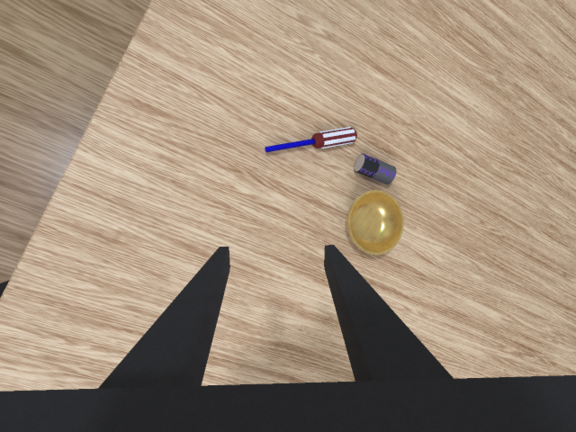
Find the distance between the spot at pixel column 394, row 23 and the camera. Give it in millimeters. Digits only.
498
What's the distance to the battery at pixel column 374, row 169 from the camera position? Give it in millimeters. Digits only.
452
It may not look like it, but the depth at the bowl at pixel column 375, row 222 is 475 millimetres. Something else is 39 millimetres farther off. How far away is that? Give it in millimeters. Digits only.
514
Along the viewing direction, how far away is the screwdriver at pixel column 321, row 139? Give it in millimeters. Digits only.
433
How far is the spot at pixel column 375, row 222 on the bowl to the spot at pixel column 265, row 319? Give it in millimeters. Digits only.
194
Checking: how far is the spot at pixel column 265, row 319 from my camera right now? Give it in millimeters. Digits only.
424
